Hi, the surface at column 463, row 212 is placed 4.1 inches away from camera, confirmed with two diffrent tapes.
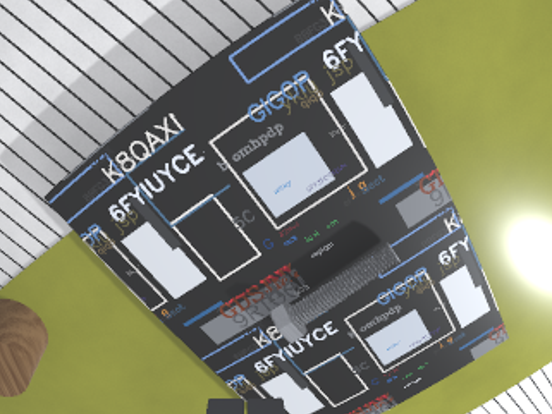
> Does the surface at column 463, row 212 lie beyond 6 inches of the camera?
No.
